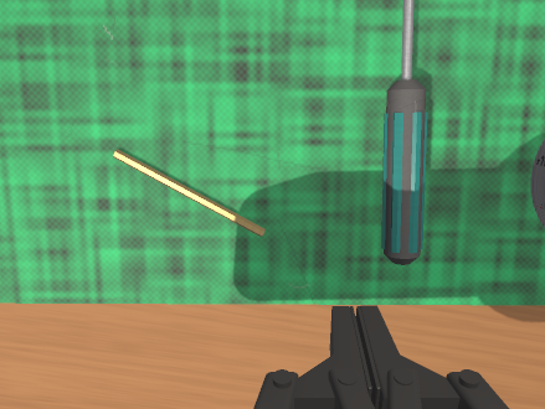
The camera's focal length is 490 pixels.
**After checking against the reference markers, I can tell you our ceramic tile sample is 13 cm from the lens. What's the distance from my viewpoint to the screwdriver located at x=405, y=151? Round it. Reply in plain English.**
The screwdriver located at x=405, y=151 sits about 15 cm away.

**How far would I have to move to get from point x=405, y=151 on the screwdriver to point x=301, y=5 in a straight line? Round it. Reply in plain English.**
Around 6 cm, point to point.

